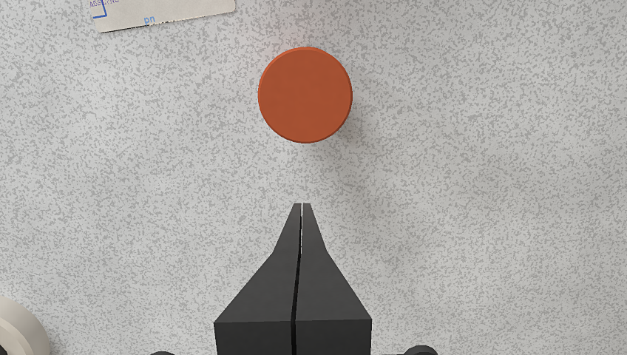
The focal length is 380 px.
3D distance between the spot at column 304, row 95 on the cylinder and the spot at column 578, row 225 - 0.234 m
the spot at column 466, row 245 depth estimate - 0.278 m
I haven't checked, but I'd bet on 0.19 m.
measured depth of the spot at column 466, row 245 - 0.278 m
